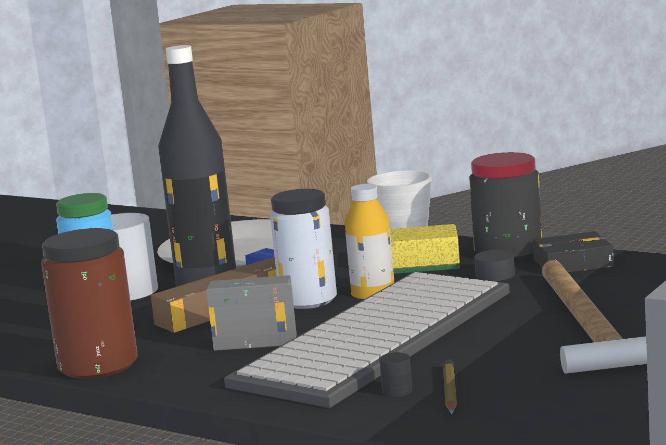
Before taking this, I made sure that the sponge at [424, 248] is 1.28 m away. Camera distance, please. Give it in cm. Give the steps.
Distance ~ 128.0 cm (as stated)
So the depth is 128.0 cm.
